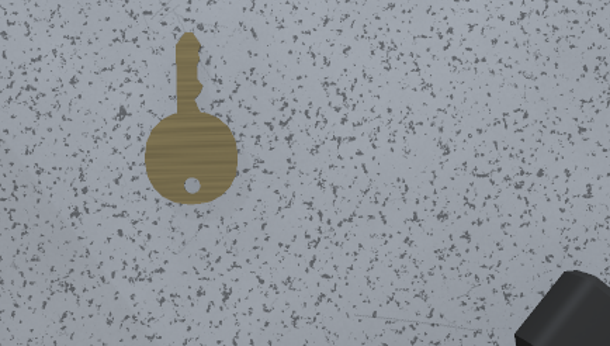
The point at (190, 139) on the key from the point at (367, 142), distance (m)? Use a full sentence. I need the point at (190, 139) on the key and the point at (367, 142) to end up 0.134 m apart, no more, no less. The point at (190, 139) on the key and the point at (367, 142) are 0.045 m apart.
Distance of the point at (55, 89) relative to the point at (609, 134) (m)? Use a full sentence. A straight line from the point at (609, 134) to the point at (55, 89) would be 0.141 m long.
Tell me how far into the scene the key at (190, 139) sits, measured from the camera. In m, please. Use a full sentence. The camera depth at the key at (190, 139) is 0.209 m.
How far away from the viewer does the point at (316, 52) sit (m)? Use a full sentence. Seen from the camera, the point at (316, 52) lies at a depth of 0.216 m.
